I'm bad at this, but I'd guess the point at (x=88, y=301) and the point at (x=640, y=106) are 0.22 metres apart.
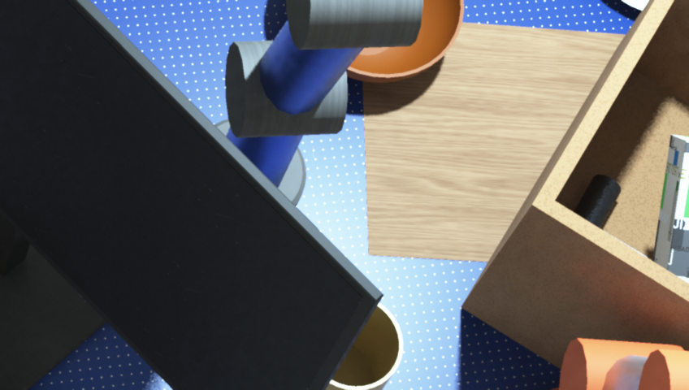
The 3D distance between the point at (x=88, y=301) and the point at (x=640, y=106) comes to 0.58 metres.
